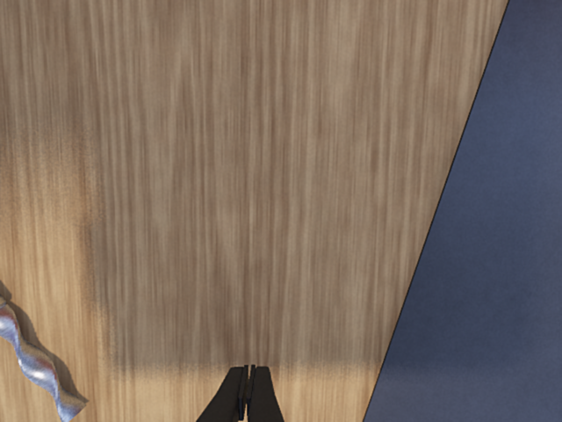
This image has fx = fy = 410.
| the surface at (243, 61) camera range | 10 cm. |
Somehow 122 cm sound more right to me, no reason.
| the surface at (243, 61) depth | 10 cm. |
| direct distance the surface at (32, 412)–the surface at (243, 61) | 11 cm. |
